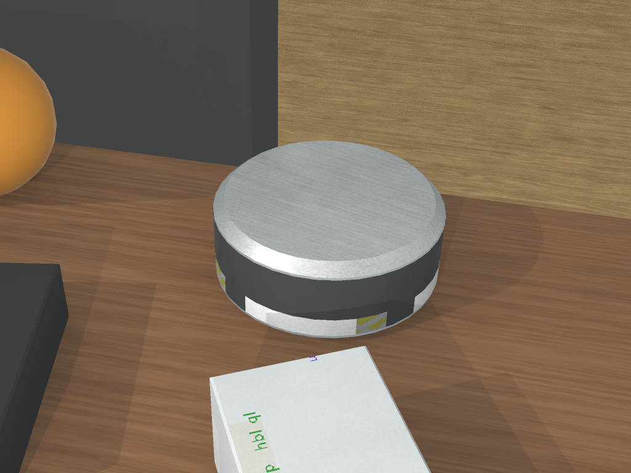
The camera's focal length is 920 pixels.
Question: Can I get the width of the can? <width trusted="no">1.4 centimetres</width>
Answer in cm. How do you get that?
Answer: Depth ~ 32.6 cm
Opposite edges: (214, 239), (442, 239)
Span in pixels = 442 - 214 = 228 px
Actual span = depth * span in pixels / focal length = 32.6 * 228 / 920 = 8.1 cm
